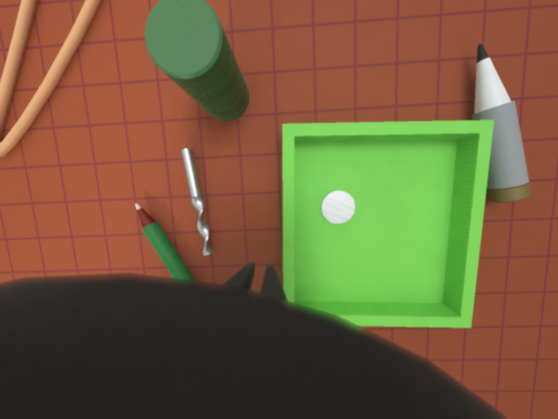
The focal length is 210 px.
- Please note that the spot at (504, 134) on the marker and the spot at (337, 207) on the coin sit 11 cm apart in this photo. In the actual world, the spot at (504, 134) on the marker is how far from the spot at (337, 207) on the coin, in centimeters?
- 11 cm
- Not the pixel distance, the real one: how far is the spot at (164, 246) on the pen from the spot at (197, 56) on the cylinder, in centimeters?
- 12.7 cm
